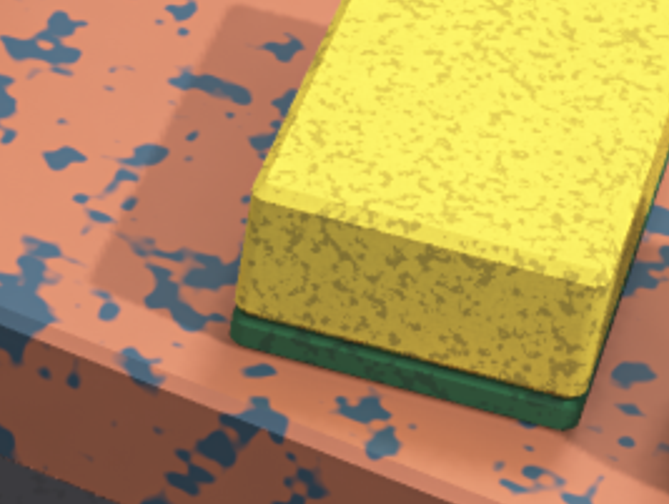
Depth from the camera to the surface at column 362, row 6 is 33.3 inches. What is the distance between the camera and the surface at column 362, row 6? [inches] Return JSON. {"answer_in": 33.3}
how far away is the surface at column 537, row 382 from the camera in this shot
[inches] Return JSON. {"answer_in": 31.6}
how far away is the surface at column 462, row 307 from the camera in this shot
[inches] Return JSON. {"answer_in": 31.4}
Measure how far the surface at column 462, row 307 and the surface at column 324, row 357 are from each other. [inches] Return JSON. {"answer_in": 1.1}
